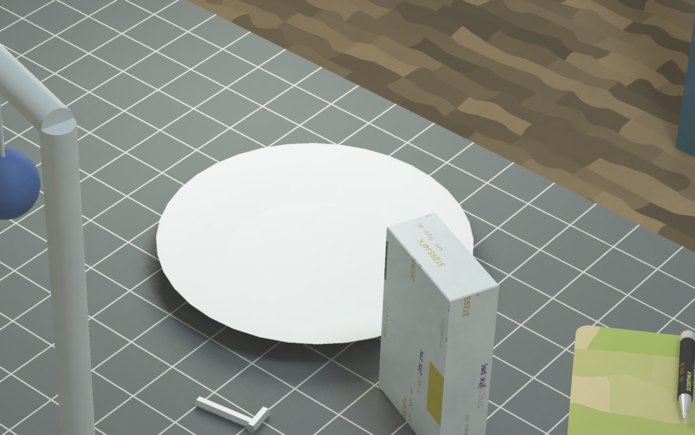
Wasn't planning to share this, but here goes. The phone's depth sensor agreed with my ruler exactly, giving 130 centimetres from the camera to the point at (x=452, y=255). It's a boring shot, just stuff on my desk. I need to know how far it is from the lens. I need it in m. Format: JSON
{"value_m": 1.3}
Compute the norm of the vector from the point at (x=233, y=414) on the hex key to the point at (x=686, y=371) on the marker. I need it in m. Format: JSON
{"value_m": 0.29}
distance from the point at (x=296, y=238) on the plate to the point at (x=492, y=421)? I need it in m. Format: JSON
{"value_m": 0.21}
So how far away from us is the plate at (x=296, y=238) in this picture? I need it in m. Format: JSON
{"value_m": 1.51}
